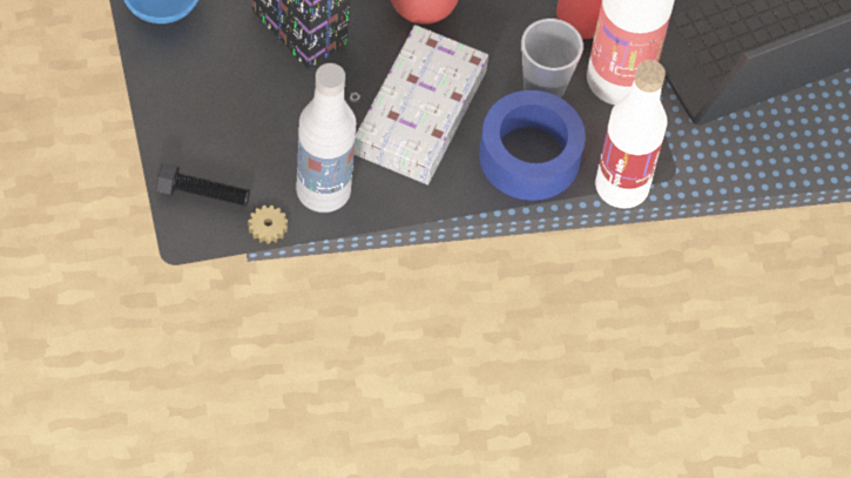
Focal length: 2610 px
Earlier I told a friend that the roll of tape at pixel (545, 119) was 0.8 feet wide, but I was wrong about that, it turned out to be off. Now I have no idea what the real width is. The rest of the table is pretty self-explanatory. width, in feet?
0.4 feet
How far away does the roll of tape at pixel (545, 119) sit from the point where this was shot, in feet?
9.5 feet
